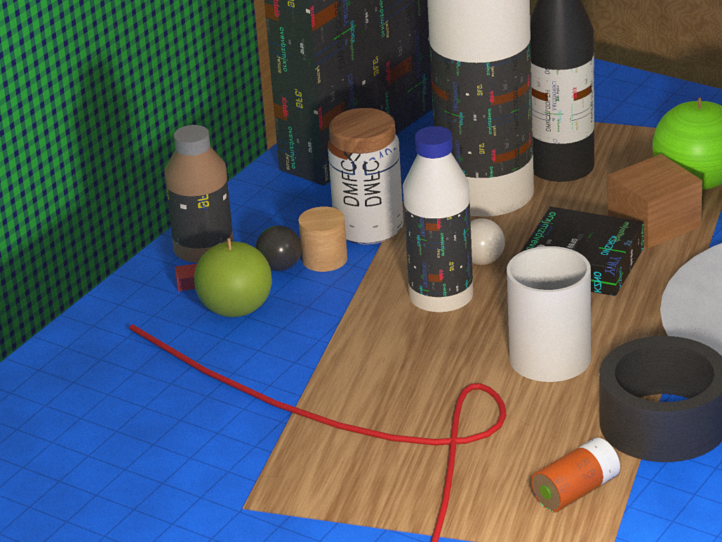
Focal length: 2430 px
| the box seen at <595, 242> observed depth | 207 cm |
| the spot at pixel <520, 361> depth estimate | 195 cm |
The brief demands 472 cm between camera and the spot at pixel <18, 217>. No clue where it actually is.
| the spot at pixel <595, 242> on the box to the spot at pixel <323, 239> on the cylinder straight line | 23 cm |
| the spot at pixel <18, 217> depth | 238 cm |
